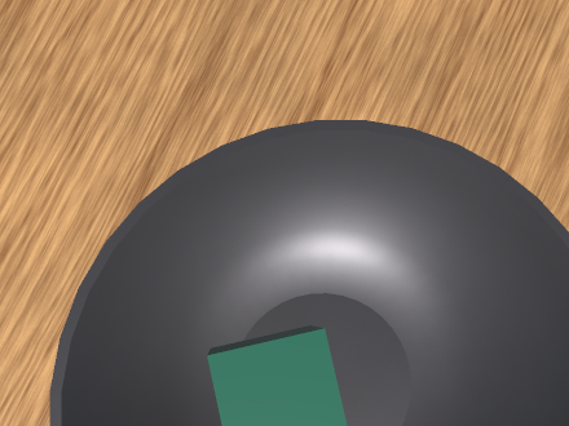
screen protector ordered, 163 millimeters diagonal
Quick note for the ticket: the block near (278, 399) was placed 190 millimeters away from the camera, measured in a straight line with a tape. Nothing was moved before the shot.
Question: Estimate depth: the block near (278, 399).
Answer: It's 190 millimeters away.

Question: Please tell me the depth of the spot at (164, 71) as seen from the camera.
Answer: That's 244 millimeters.

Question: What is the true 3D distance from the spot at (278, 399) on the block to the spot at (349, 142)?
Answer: I get 78 millimeters.

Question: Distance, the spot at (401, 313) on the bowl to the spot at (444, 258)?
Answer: Straight line: 26 millimeters.

